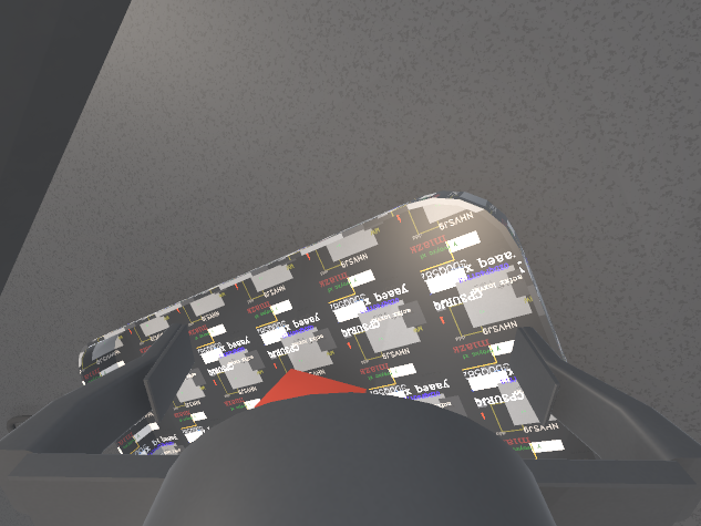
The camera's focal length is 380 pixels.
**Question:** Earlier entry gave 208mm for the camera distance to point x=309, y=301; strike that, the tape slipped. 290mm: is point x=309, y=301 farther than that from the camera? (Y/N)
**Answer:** N

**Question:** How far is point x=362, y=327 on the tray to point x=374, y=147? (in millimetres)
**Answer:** The distance from point x=362, y=327 on the tray to point x=374, y=147 is 97mm.

